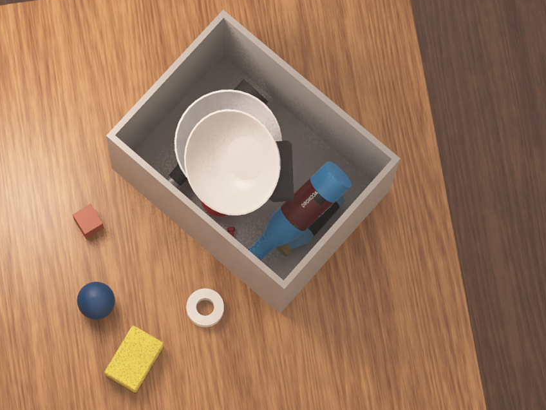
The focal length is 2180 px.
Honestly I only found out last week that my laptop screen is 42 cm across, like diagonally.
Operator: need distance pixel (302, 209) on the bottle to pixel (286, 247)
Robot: ~10 cm
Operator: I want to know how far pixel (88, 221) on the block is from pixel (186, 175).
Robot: ~21 cm
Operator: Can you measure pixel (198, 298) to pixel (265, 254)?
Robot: ~14 cm
